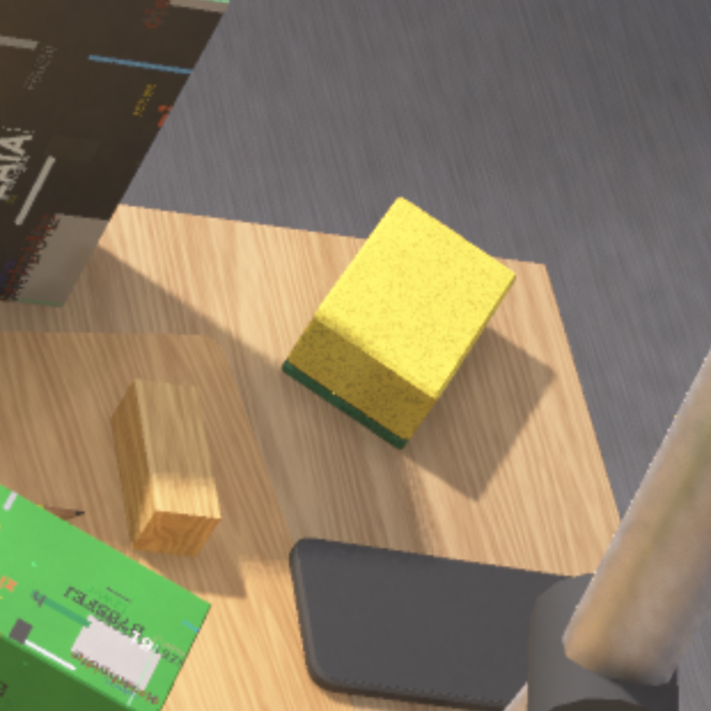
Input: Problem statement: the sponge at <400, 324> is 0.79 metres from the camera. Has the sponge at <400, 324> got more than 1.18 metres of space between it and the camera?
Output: no
